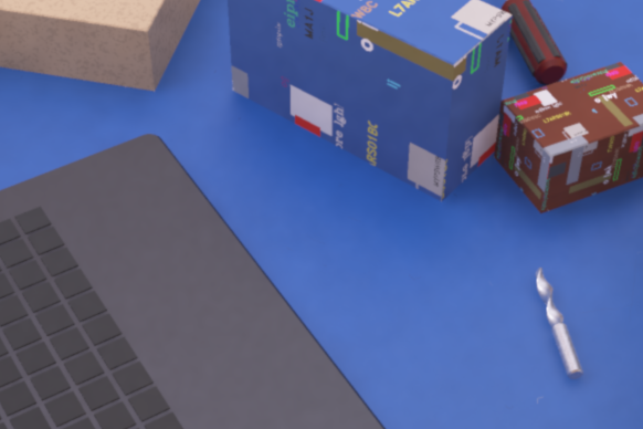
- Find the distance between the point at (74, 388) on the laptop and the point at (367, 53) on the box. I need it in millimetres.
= 249
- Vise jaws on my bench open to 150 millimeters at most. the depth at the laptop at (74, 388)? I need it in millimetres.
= 687
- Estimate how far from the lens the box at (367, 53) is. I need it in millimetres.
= 765
